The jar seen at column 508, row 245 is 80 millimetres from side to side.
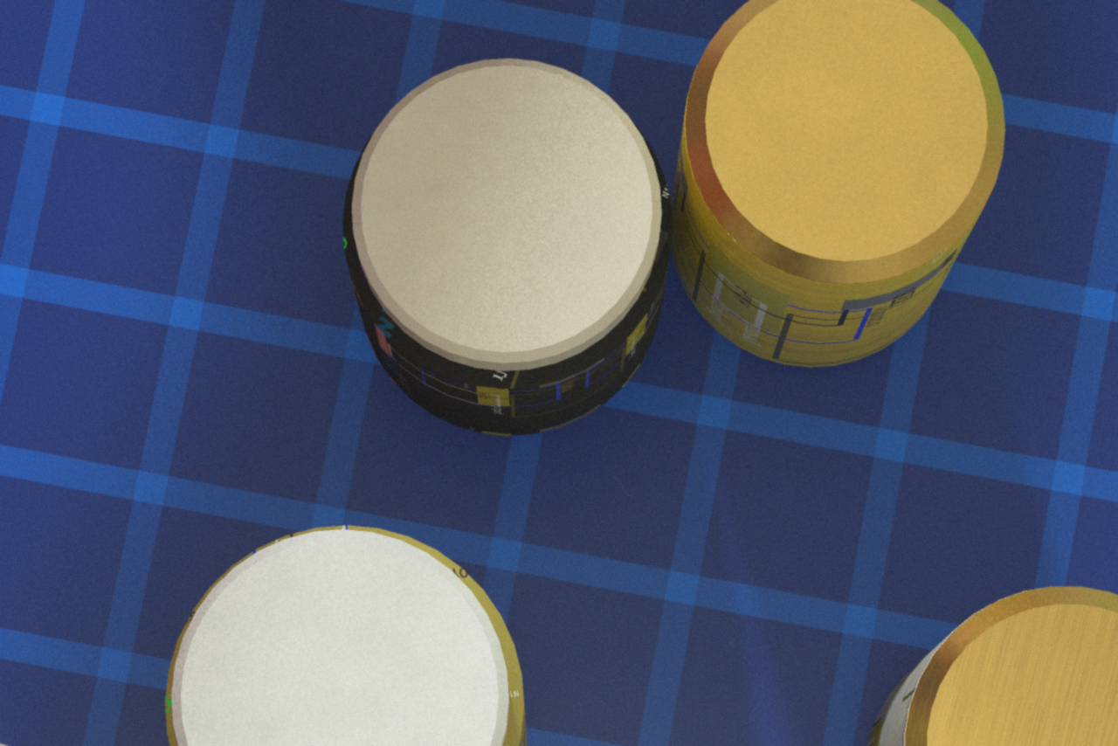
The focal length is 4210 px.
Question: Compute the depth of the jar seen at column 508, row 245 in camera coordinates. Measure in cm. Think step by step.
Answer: Physical size ≈ 8.0 cm (from the question)
Endpoints: (353, 285), (670, 206)
Size in the image = √((670 − 353)² + (285 − 206)²) = 327 px
Depth = focal length × physical size ÷ size in the image = 4210 × 8.0 ÷ 327 = 103.0 cm
